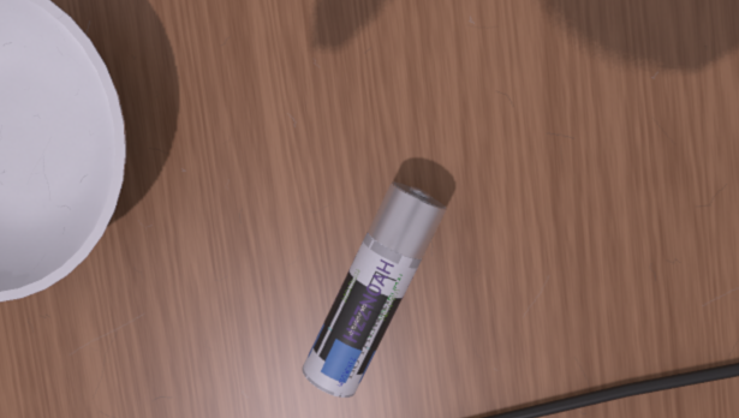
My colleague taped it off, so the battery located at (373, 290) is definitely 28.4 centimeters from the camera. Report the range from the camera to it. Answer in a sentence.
That's 28.4 centimeters.
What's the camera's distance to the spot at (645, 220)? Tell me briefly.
29.2 centimeters from the camera.
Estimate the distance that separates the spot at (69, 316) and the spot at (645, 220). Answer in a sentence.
It comes to 26.4 centimeters.
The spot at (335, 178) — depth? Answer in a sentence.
The depth is 30.6 centimeters.
